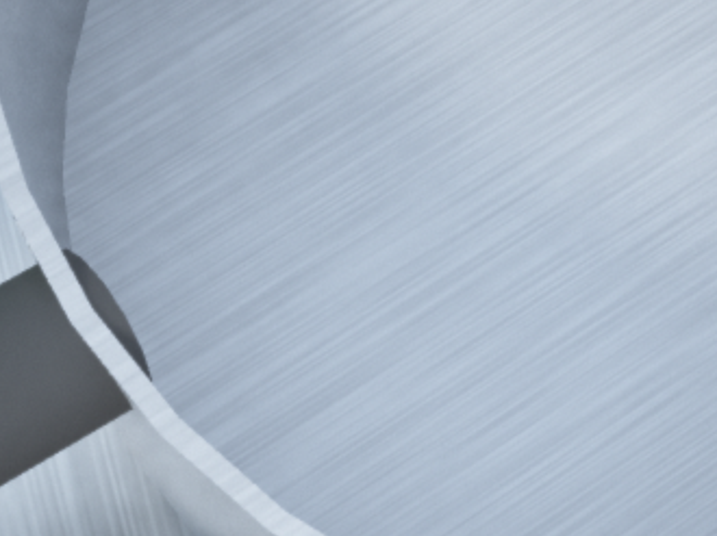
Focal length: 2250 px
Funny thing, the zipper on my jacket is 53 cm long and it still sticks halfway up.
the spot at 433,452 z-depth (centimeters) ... 38
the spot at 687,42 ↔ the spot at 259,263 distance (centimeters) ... 9
